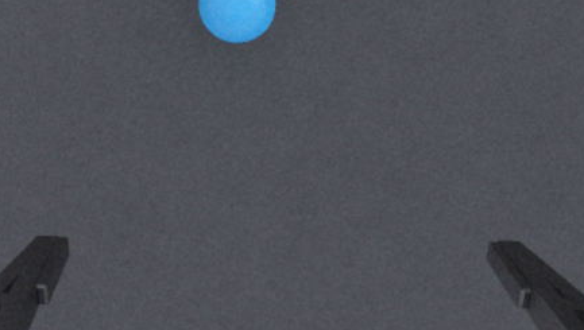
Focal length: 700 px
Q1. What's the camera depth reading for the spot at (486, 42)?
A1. That's 38.8 centimeters.

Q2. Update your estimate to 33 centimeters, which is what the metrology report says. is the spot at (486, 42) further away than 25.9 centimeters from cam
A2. Yes

